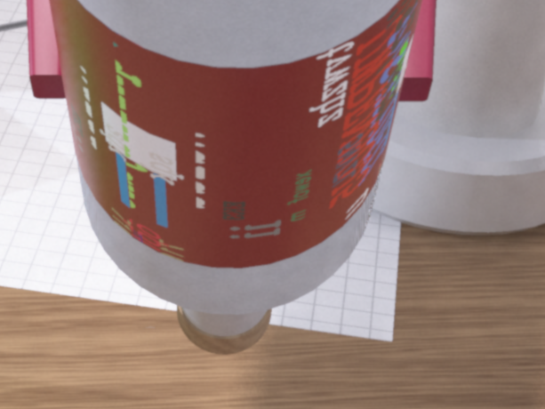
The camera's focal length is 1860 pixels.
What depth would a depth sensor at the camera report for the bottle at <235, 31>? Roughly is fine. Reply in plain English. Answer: Somewhere near 32 cm.
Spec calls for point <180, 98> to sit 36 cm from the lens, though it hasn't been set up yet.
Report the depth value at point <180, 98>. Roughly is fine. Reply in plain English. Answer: Close to 34 cm.
